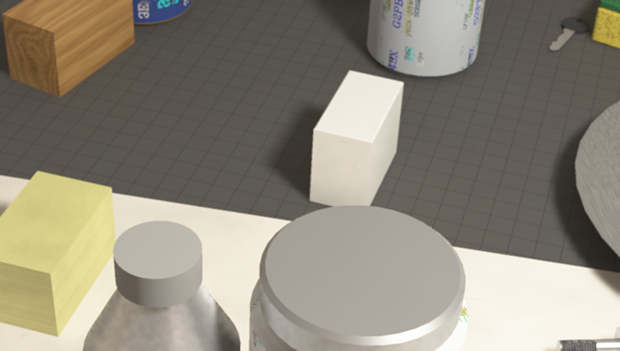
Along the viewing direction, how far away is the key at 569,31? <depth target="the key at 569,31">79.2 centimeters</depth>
79.2 centimeters
